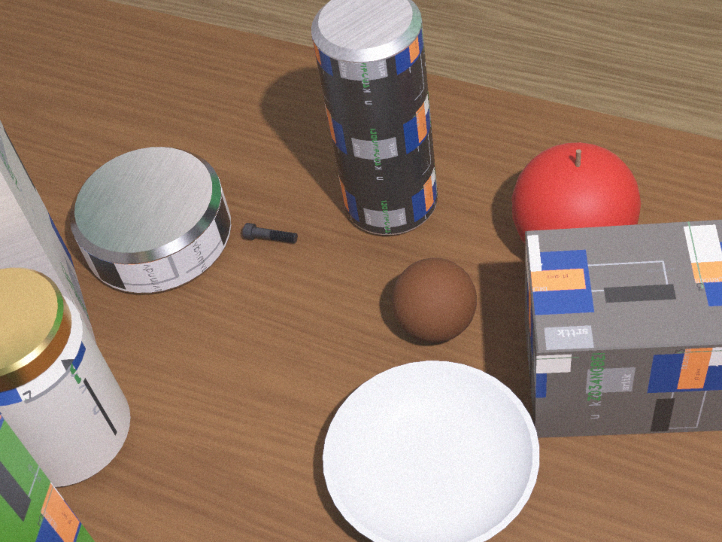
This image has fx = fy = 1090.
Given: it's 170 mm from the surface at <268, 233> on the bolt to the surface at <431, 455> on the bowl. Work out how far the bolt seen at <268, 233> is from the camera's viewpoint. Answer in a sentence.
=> The camera is separated from the bolt seen at <268, 233> by 625 mm.
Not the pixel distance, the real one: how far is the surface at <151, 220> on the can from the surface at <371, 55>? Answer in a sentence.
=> The distance from the surface at <151, 220> on the can to the surface at <371, 55> is 166 mm.
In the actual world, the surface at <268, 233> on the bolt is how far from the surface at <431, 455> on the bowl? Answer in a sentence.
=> Going straight from the surface at <268, 233> on the bolt to the surface at <431, 455> on the bowl covers 170 mm.
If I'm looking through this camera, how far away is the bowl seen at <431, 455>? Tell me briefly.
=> The depth of the bowl seen at <431, 455> is 530 mm.
